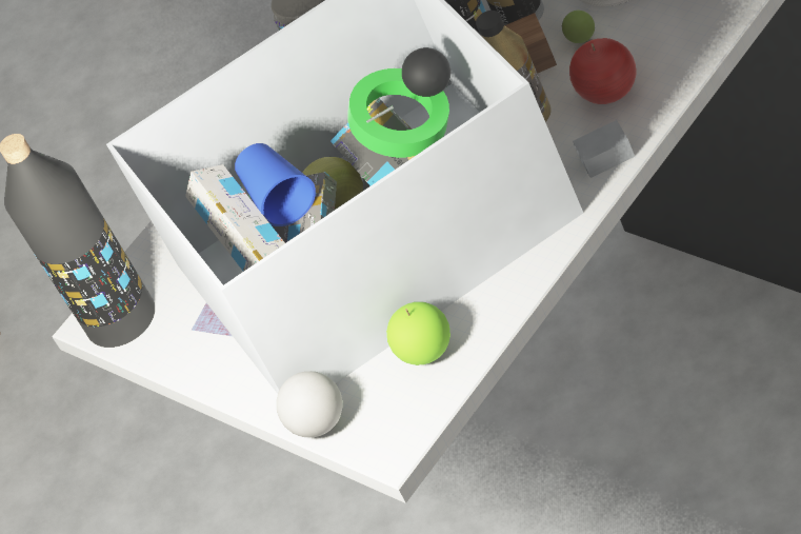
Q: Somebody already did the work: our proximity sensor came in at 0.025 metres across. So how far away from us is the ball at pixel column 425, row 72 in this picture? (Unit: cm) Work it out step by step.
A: Actual size ~ 5.5 cm
Opposite edges: (409, 55), (443, 89)
Size in pixels = sqrt((443 - 409)**2 + (89 - 55)**2) = 48 px
Focal length ~ 2820 px
Distance = focal length * actual size / size in pixels = 2820 * 5.5 / 48 = 323.1 cm
